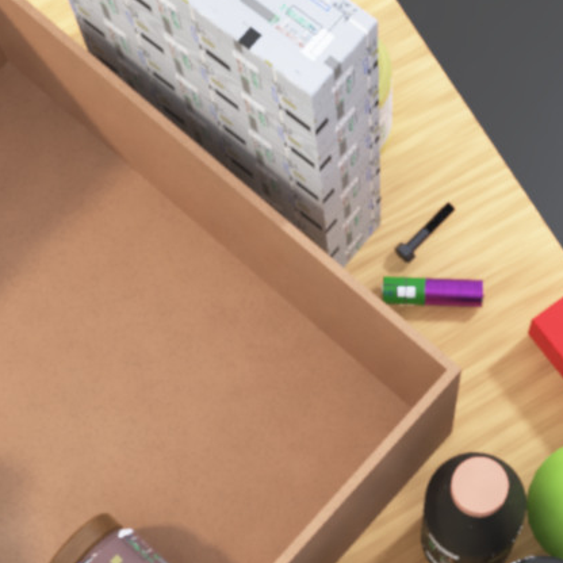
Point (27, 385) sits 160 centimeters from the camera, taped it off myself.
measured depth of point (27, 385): 160 centimeters.
